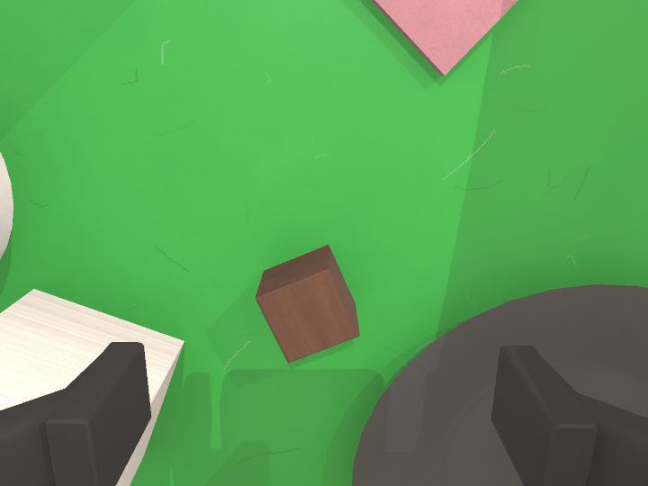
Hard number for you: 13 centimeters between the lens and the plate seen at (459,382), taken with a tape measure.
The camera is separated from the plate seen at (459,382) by 13 centimeters.
